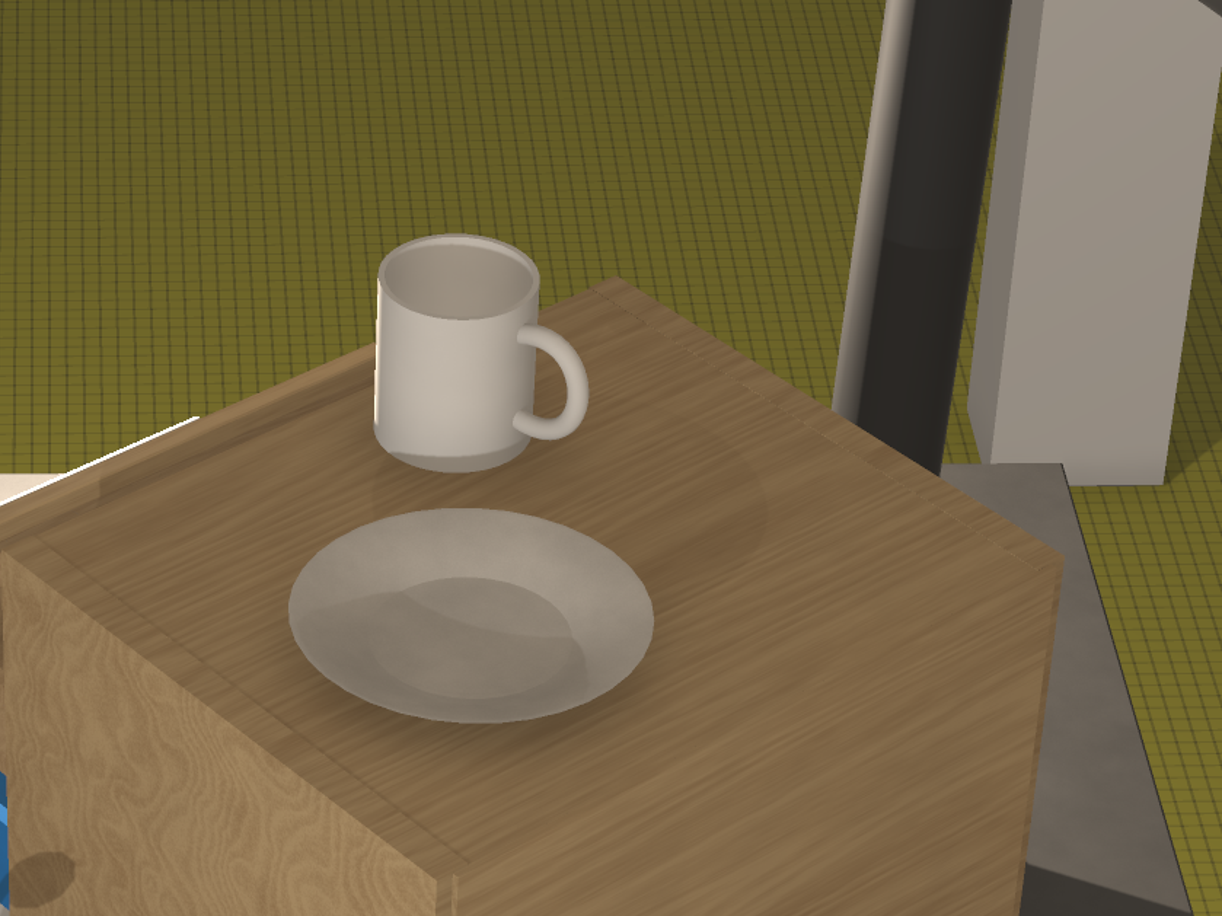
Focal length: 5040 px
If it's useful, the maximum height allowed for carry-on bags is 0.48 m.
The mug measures 0.09 m across.
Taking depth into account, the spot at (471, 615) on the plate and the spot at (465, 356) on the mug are 0.13 m apart.
